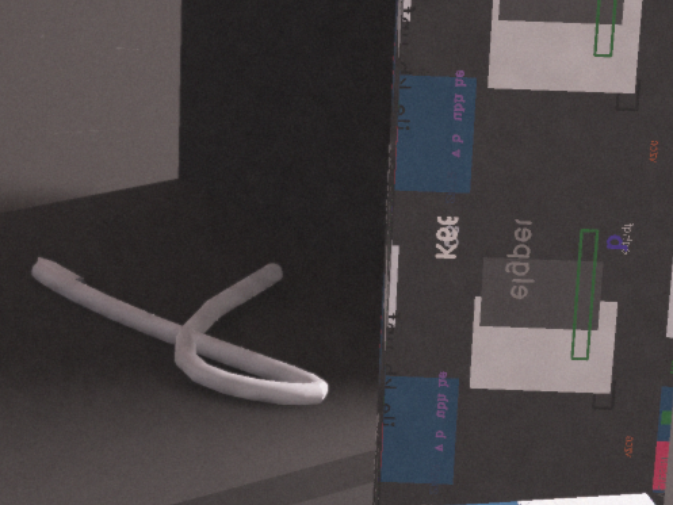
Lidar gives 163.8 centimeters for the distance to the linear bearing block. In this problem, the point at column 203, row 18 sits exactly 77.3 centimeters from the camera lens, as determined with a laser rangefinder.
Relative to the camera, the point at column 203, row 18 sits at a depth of 77.3 centimeters.
